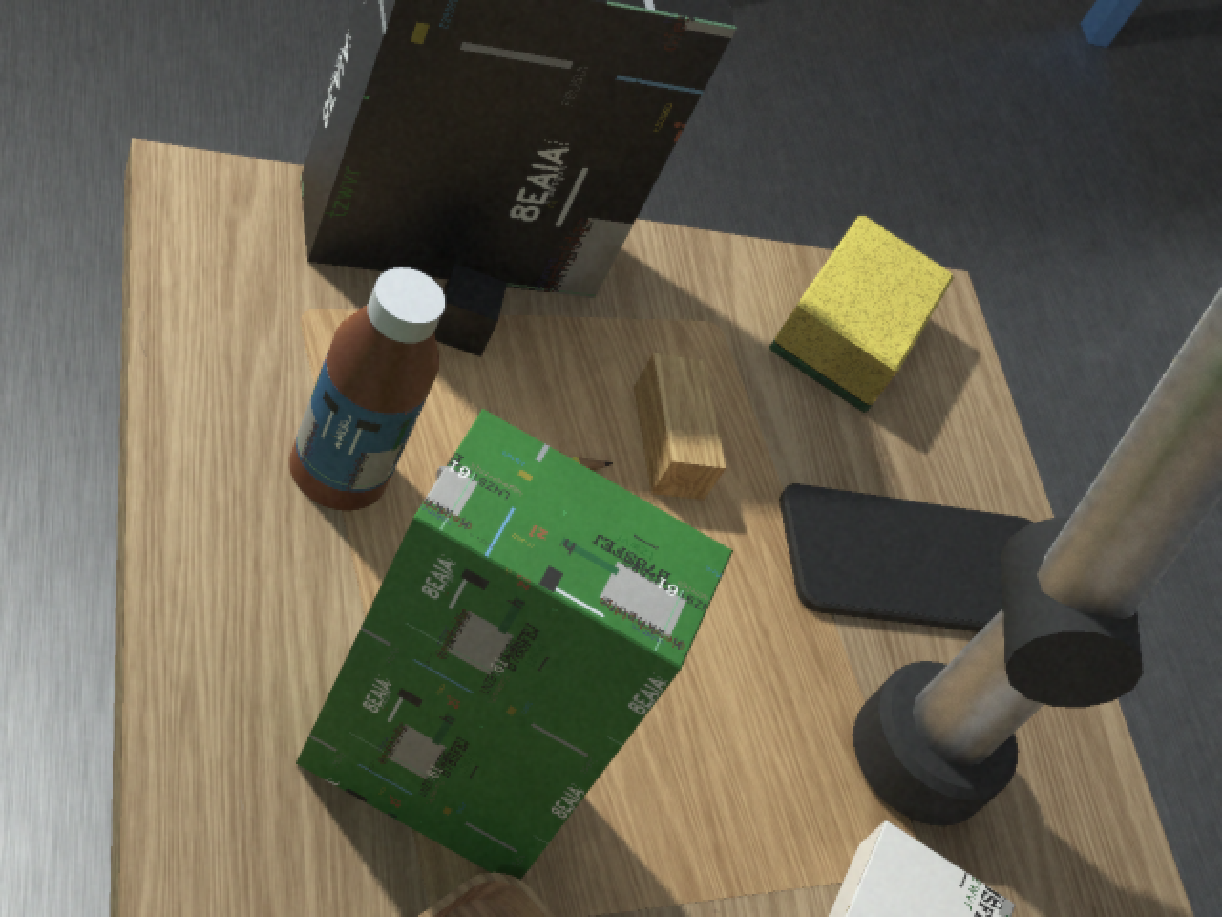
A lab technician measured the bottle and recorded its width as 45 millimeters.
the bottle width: 45 millimeters
